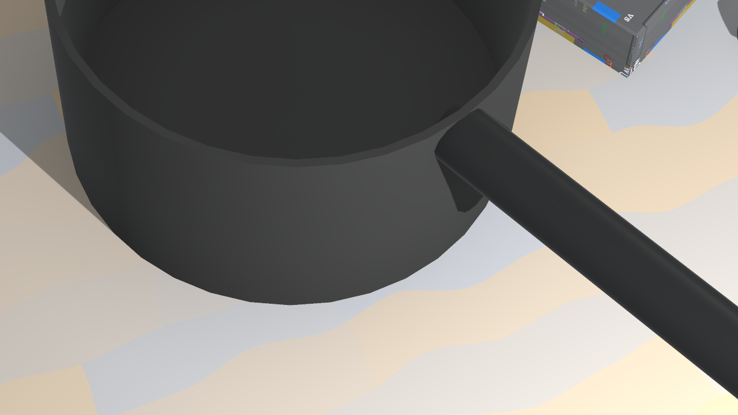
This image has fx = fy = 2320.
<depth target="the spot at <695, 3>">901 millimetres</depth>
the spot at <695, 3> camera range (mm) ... 901
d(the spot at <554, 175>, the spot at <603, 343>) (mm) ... 106
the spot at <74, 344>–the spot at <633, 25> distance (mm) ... 236
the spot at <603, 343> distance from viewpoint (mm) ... 821
